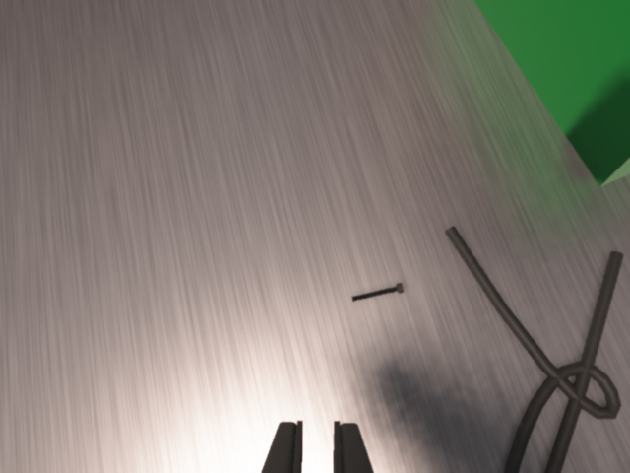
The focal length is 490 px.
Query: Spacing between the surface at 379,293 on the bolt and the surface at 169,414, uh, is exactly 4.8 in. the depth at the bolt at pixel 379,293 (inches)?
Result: Around 9.6 in.
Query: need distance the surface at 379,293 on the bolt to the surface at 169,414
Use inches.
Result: 4.8 in.
